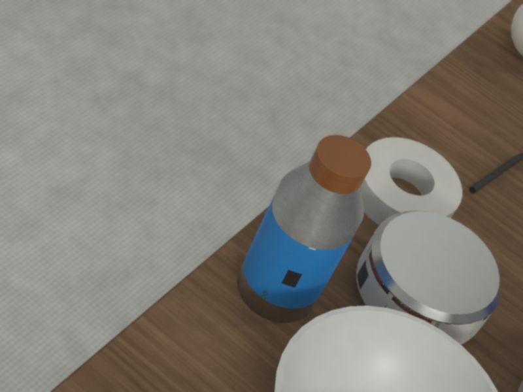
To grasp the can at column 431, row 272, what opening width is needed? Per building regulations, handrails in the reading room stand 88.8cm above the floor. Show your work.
Depth ~ 65.4 cm
Opposite edges: (367, 245), (499, 299)
Size in pixels = sqrt((499 - 367)**2 + (299 - 245)**2) = 143 px
Focal length ~ 1090 px
Real size = depth * size in pixels / focal length = 65.4 * 143 / 1090 = 8.6 cm
